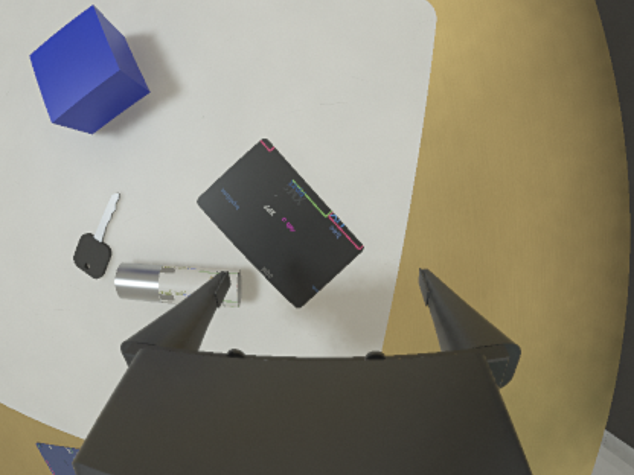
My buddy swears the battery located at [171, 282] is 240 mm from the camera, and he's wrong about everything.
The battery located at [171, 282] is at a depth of 182 mm.
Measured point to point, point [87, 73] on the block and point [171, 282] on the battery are 114 mm apart.
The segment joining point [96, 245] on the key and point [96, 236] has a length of 5 mm.
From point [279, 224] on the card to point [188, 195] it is 55 mm.
